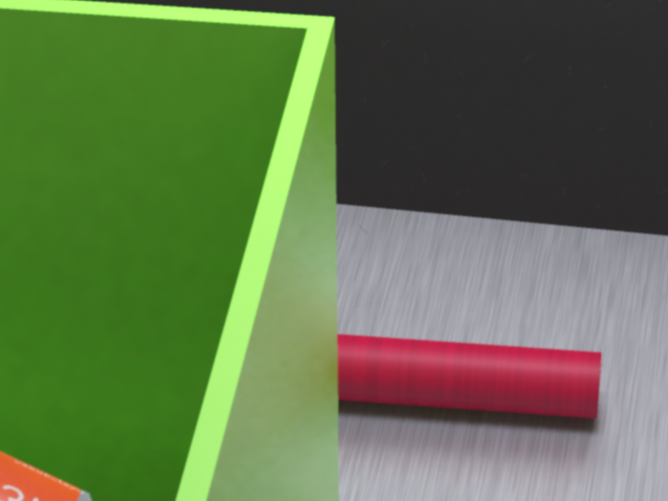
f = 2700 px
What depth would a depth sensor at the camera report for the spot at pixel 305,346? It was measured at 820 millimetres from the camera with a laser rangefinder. 820 millimetres
